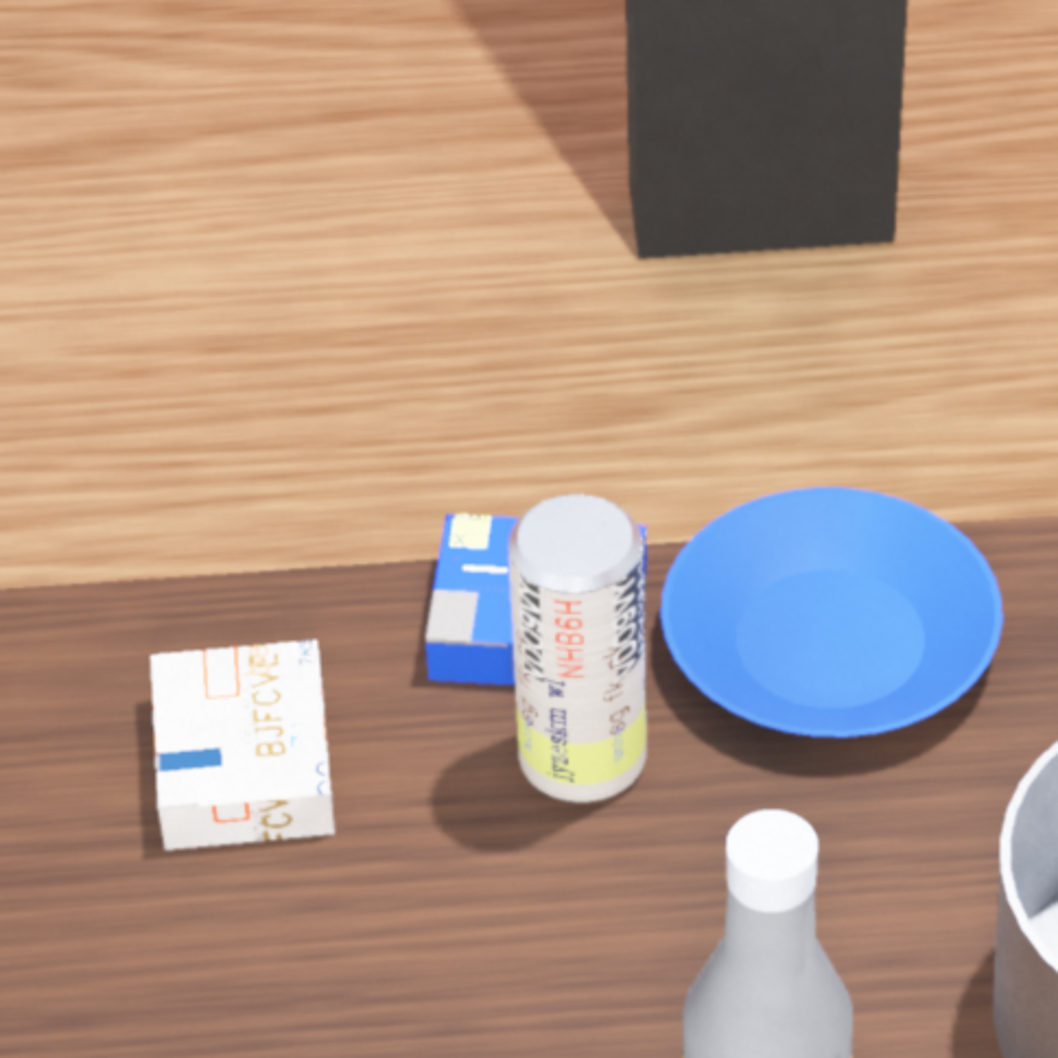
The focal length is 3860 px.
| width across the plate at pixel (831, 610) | 0.14 m |
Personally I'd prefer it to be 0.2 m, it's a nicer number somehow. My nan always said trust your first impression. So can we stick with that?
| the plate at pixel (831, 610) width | 0.14 m |
